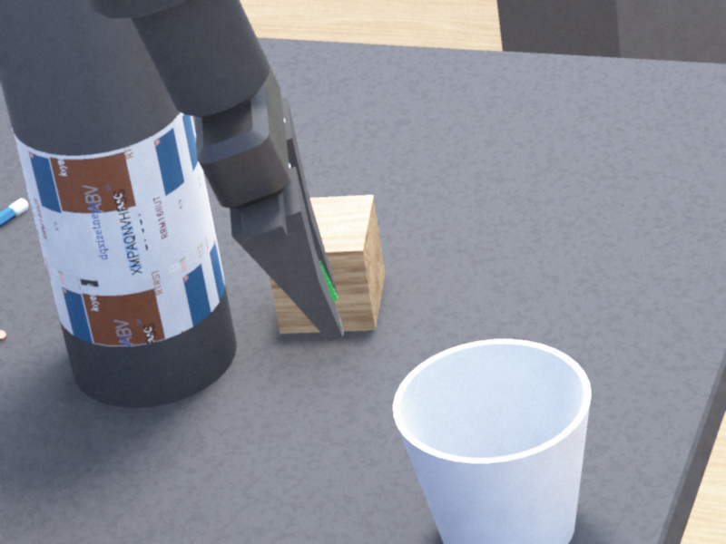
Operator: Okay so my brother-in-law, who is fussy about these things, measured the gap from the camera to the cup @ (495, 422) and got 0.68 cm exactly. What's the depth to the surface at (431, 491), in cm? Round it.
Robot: 113 cm
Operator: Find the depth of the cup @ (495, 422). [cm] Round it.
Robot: Roughly 118 cm. The 0.68 cm figure must have the wrong number or unit.
